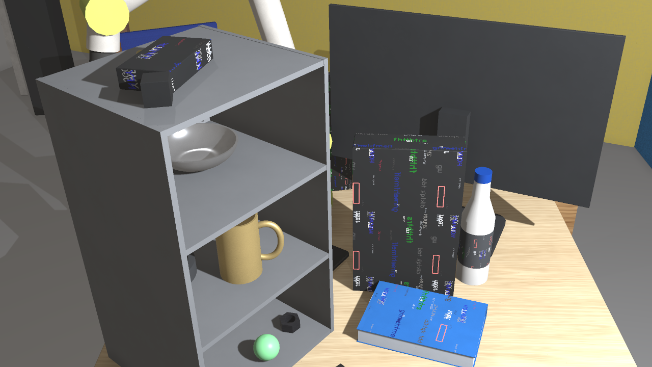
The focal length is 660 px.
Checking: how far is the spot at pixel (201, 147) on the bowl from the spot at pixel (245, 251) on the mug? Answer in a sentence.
That's roughly 0.18m.
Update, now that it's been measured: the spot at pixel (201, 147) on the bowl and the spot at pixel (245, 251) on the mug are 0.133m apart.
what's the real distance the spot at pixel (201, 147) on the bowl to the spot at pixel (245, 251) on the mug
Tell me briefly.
Straight line: 0.133m.
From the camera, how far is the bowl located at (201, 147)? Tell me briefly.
0.755m.
